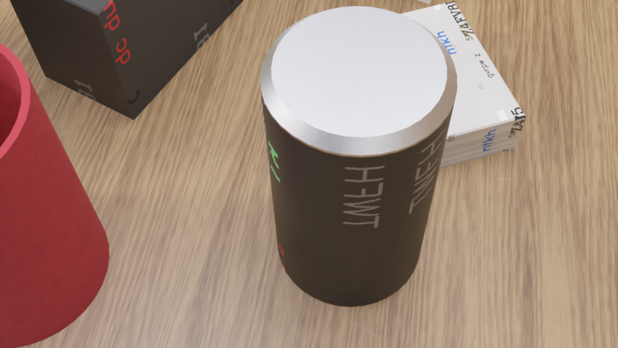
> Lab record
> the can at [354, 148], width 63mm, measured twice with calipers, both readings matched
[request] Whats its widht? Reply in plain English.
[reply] 63mm wide.
